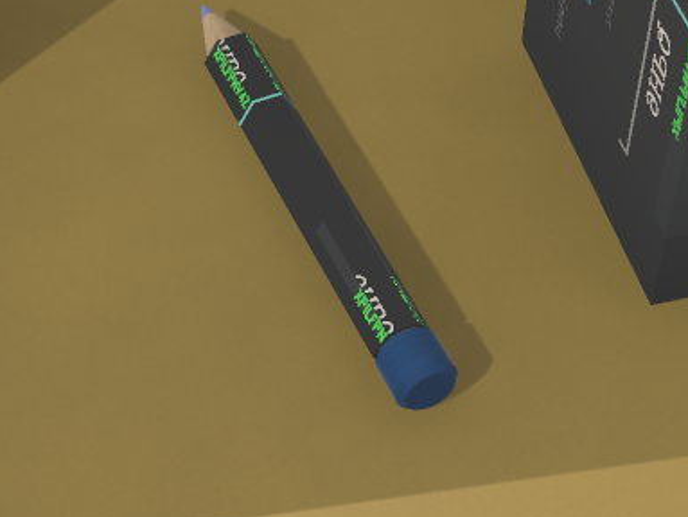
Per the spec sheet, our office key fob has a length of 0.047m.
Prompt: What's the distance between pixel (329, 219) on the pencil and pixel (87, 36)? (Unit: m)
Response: approximately 0.068m

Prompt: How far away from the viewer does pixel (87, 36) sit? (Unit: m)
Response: approximately 0.337m

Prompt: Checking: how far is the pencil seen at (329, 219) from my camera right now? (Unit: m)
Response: approximately 0.297m

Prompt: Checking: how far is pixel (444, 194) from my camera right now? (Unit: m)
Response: approximately 0.314m

